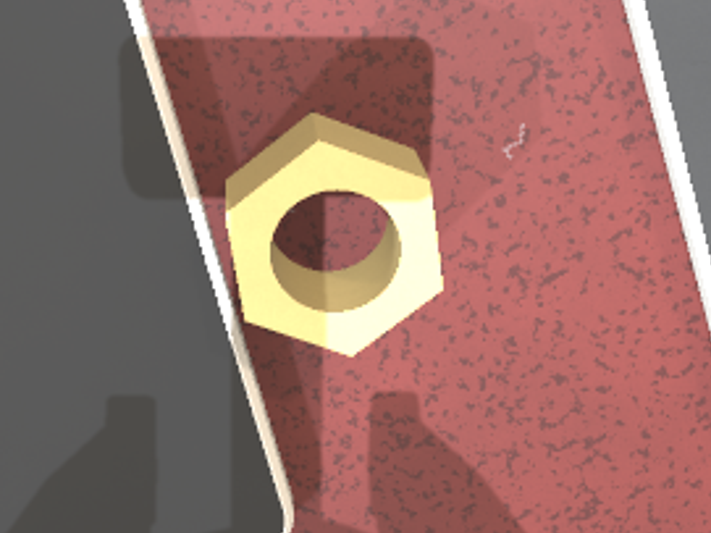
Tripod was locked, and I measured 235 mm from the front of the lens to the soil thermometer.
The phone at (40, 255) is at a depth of 229 mm.
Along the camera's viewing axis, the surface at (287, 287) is 227 mm out.
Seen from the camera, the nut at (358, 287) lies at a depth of 234 mm.
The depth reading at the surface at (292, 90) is 229 mm.
